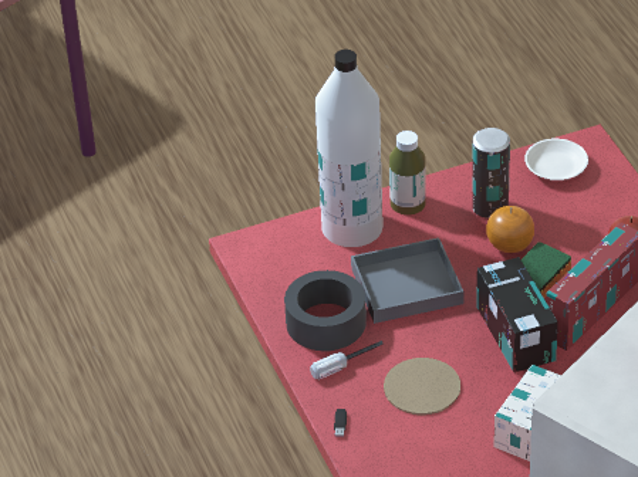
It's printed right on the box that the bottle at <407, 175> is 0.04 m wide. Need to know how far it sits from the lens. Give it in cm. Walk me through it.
True size = 4.0 cm (given)
Opposite edges: (390, 172), (425, 172)
Size in the image = 425 - 390 = 35 px
Focal length ≈ 2350 px
Distance from the camera = focal length × true size / size in the image = 2350 × 4.0 / 35 = 268.6 cm
